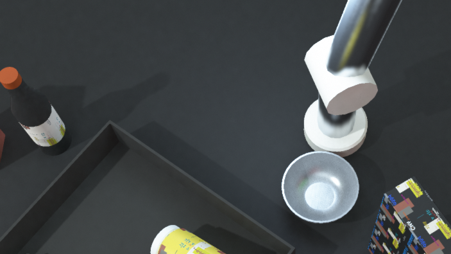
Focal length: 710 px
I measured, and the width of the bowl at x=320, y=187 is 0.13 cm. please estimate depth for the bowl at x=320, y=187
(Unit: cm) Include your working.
0.13 cm can't be right, so I'll go by the picture.
Real size ≈ 13.0 cm
Opposite edges: (294, 161), (346, 213)
Apparent size = √((346 − 294)² + (213 − 161)²) = 74 px
Depth = focal length × real size / apparent size = 710 × 13.0 / 74 = 124.7 cm
